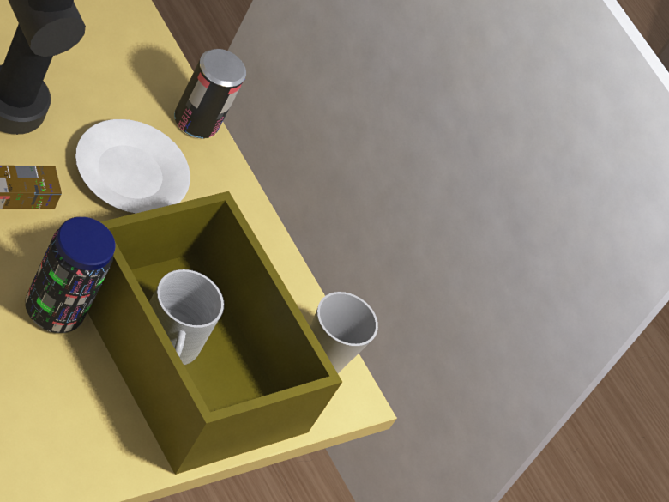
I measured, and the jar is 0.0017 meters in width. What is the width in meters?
It looks closer to 0.08 meters, so I'd double-check that 0.0017 meters.

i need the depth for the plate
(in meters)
Roughly 2.88 meters.

